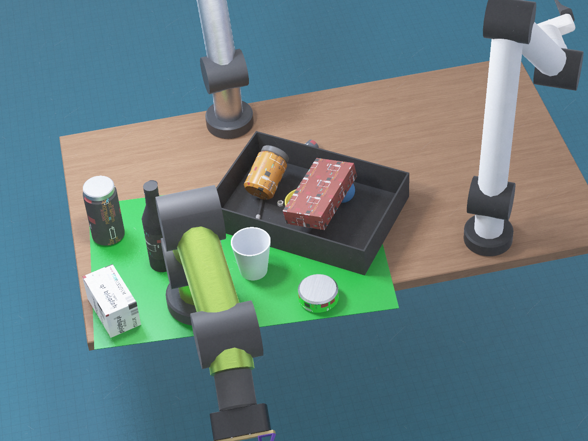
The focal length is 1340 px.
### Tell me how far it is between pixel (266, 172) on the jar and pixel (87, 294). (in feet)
1.6 feet

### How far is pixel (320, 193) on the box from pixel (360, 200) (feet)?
0.5 feet

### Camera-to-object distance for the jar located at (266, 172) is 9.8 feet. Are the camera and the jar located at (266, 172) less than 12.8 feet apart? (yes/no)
Yes

